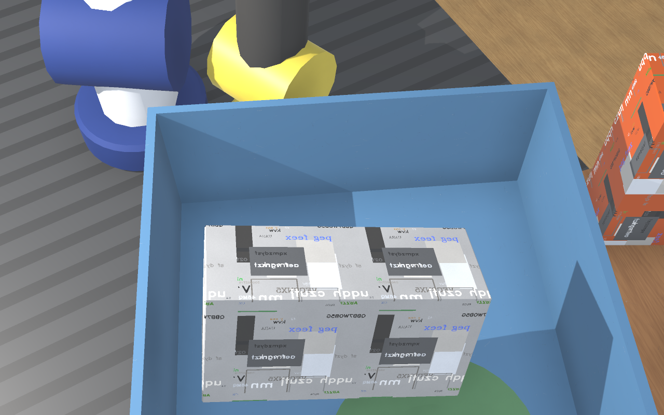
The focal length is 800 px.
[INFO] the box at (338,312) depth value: 0.462 m
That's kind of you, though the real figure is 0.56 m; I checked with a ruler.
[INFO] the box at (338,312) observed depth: 0.56 m
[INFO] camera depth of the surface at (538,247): 0.78 m
